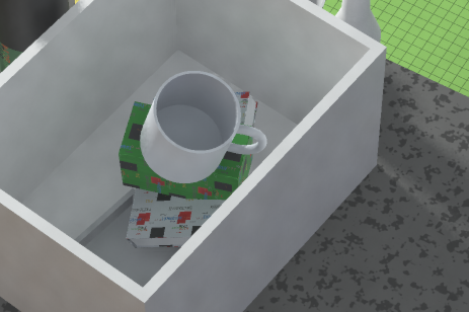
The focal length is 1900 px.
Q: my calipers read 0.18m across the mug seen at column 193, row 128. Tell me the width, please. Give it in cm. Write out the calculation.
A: Real size ≈ 18.0 cm (from the question)
Answer: 18.0 cm
